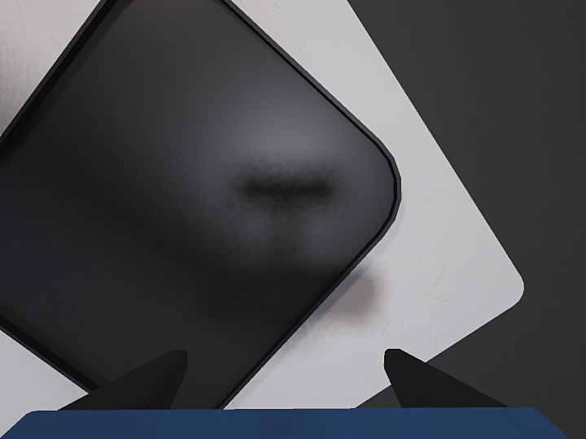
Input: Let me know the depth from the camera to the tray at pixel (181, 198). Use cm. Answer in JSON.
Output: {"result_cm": 22.6}
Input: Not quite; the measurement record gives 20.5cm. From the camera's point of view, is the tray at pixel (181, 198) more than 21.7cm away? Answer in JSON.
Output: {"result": false}
